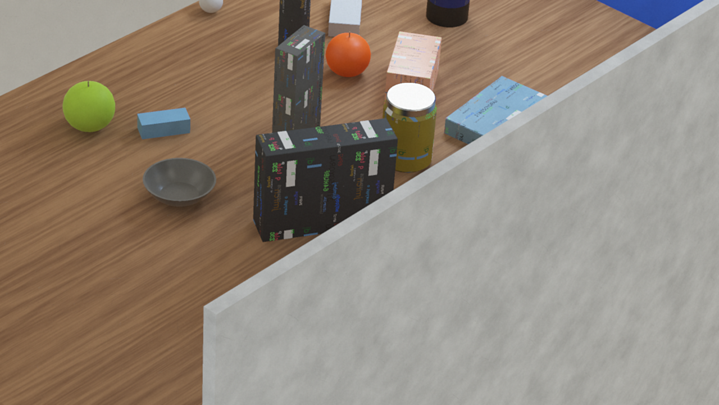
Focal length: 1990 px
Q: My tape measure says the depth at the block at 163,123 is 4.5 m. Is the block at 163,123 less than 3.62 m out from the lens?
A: No.
